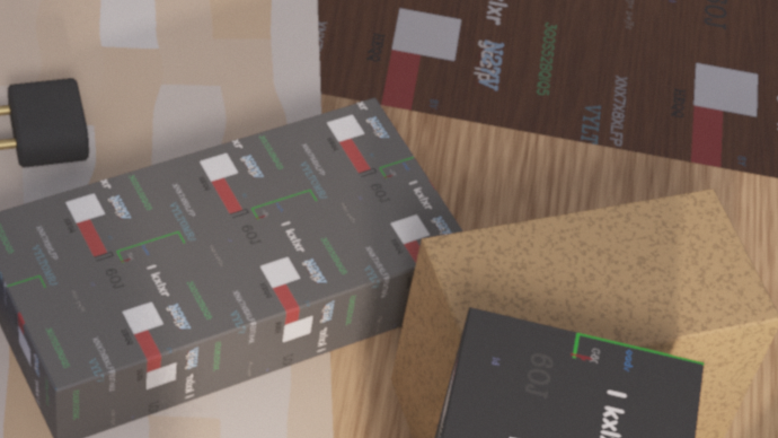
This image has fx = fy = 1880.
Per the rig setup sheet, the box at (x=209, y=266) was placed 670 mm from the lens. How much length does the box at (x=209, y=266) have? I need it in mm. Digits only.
167
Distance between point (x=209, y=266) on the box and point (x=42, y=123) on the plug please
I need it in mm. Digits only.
103
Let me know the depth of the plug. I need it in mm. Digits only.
724
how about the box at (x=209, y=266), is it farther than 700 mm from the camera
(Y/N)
N.
